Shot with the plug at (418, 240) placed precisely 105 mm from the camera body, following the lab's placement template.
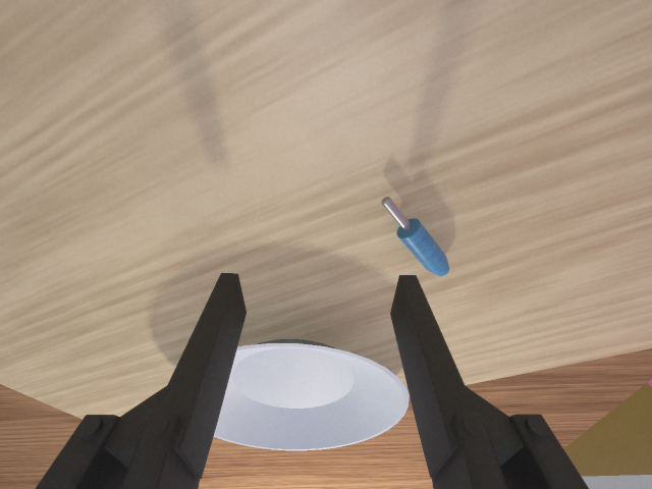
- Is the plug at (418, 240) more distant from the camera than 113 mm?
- No
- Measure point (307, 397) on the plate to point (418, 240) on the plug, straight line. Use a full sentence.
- A straight line from point (307, 397) on the plate to point (418, 240) on the plug would be 144 mm long.
